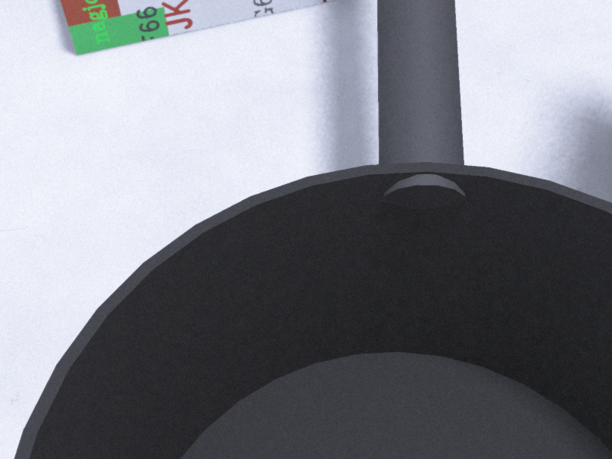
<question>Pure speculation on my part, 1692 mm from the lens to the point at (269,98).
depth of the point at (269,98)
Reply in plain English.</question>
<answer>I'd say 350 mm.</answer>
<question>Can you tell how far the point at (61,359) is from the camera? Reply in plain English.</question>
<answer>Approximately 179 mm.</answer>
